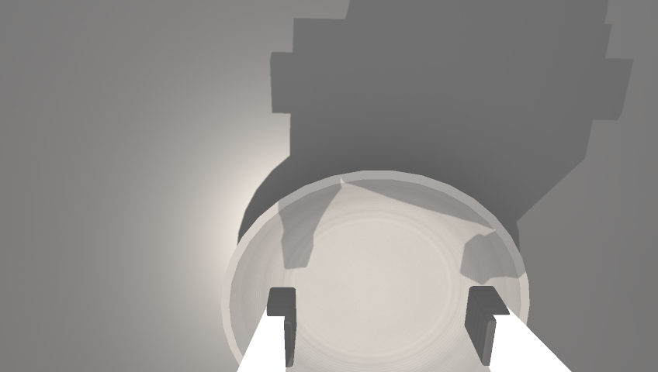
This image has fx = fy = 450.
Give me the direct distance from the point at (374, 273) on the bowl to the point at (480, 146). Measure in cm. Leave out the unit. 6.3
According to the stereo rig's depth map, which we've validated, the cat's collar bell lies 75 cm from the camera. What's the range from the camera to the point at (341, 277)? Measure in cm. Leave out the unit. 17.7
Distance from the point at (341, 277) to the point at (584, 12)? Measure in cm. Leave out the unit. 12.5
